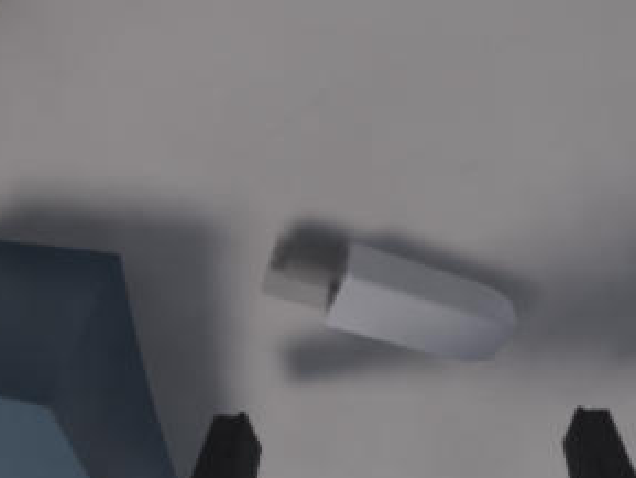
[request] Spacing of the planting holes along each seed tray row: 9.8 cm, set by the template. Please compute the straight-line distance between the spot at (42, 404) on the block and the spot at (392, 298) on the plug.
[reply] 7.2 cm
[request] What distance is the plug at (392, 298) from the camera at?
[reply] 10.6 cm
